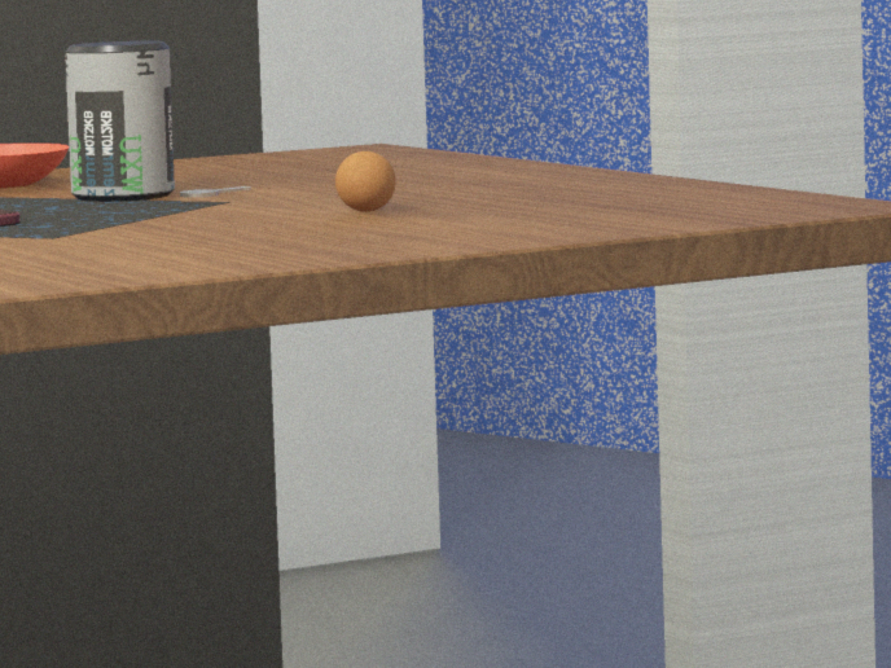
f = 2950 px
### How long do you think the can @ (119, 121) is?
Along its longest axis, the can @ (119, 121) measures 0.4 ft.

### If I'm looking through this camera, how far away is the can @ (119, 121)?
Seen from the camera, the can @ (119, 121) lies at a depth of 6.8 ft.

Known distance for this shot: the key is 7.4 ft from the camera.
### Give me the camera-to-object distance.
The key has a depth from the camera of 7.4 ft.

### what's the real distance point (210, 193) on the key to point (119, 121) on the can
Point (210, 193) on the key and point (119, 121) on the can are 0.3 ft apart.

